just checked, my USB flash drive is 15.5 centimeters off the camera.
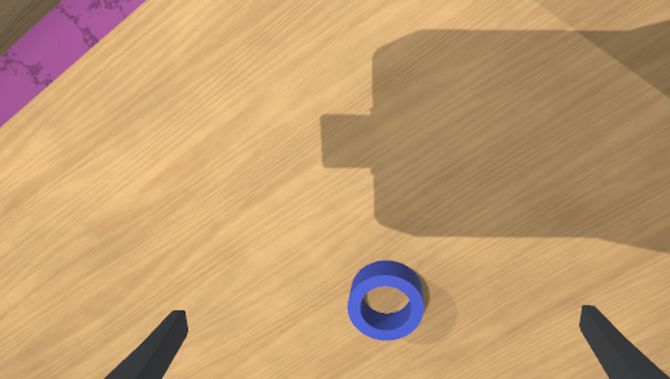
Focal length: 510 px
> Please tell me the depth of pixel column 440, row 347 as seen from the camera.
34.1 centimeters.
